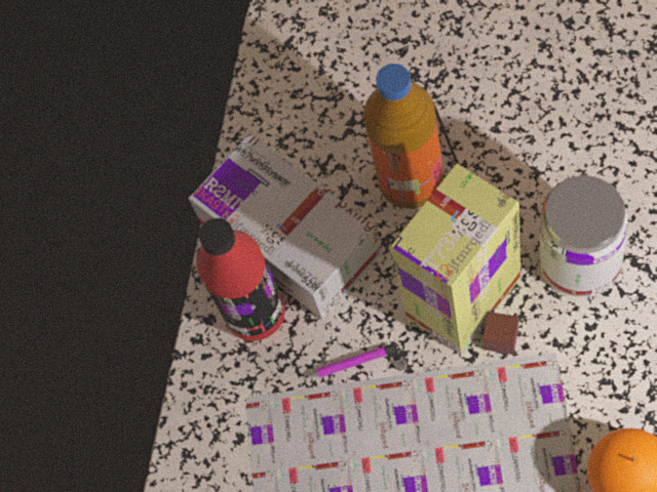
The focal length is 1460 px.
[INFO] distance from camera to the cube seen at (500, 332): 135 centimetres
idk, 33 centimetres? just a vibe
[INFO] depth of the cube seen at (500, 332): 135 centimetres
